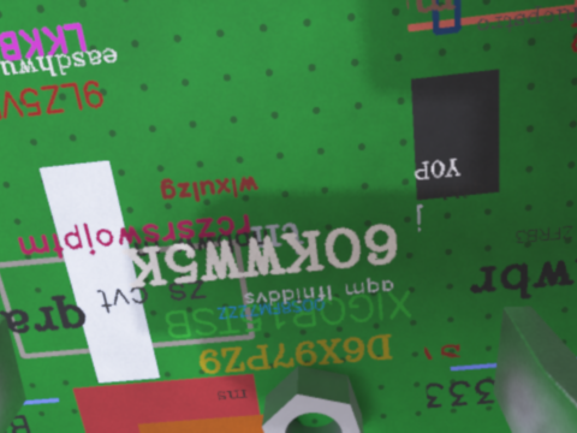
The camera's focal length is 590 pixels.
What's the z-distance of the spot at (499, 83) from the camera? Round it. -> About 14 centimeters.
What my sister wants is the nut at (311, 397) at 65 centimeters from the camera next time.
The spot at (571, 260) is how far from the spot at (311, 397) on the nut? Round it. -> About 8 centimeters.
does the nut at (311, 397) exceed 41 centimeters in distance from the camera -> No.
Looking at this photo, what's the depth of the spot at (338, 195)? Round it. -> About 15 centimeters.
